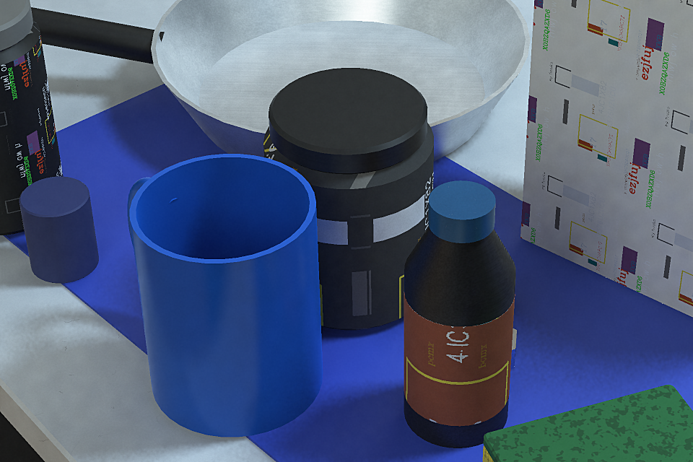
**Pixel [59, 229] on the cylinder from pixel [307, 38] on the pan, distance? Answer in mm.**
291 mm

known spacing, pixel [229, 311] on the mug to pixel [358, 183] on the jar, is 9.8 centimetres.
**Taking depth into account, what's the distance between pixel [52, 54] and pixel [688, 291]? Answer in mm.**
482 mm

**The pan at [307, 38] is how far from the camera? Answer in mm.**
1064 mm

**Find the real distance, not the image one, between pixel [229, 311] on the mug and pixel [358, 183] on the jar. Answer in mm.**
98 mm

